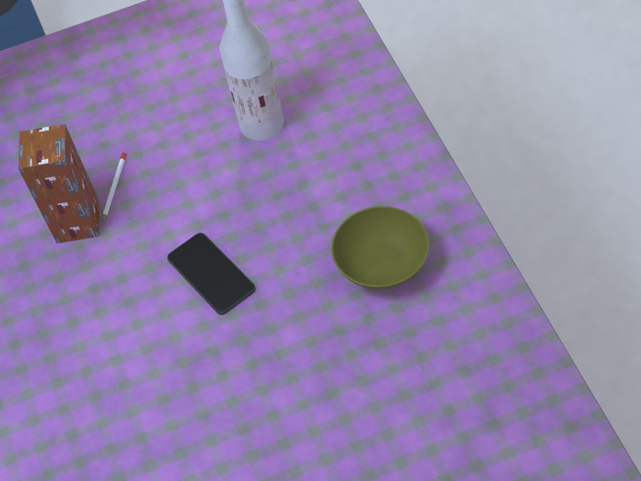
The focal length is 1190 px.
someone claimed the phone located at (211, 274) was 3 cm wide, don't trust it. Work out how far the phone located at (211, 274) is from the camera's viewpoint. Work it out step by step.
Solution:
Physical size ≈ 7.2 cm
Opposite edges: (194, 289), (227, 257)
Size in pixels = sqrt((227 - 194)^2 + (289 - 257)^2) = 46 px
Depth = focal length * physical size / size in pixels = 1190 * 7.2 / 46 = 186.3 cm
